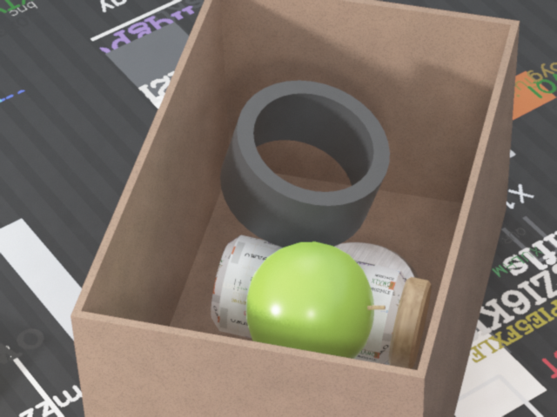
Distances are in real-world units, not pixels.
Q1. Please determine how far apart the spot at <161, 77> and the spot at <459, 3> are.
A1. Around 0.24 metres.

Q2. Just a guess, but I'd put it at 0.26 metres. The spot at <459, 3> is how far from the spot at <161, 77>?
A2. Around 0.24 metres.

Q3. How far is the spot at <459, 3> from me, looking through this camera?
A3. Around 1.62 metres.

